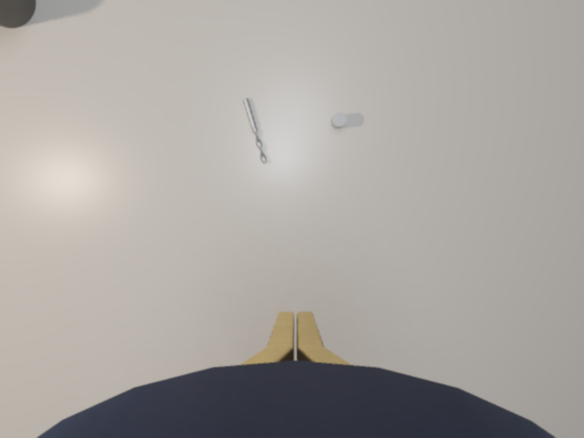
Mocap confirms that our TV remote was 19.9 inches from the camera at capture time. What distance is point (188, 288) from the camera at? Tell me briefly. The scene depth at point (188, 288) is 16.9 inches.
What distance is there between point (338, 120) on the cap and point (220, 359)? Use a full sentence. The segment joining point (338, 120) on the cap and point (220, 359) has a length of 12.2 inches.
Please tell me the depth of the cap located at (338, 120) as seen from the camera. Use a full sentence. The camera is separated from the cap located at (338, 120) by 15 inches.
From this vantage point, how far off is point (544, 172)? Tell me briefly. The distance between the lens and point (544, 172) is 16.1 inches.
